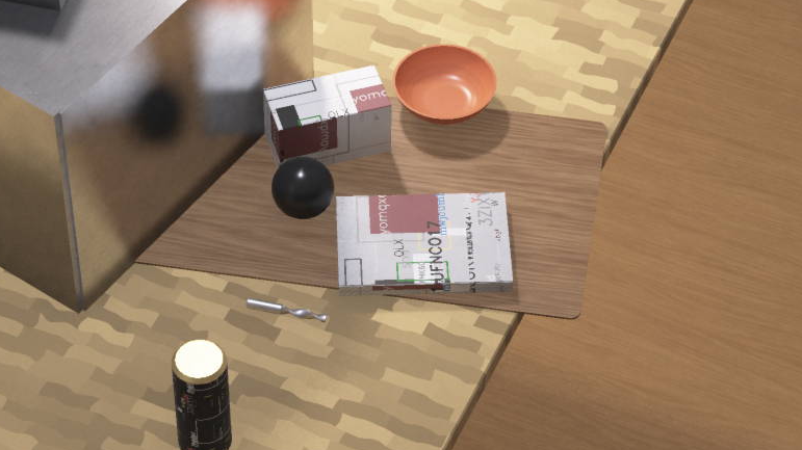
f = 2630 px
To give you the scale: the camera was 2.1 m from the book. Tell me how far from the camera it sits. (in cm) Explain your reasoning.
Distance: about 210.0 cm (given)
No estimate is needed, so the answer is 210.0 cm.
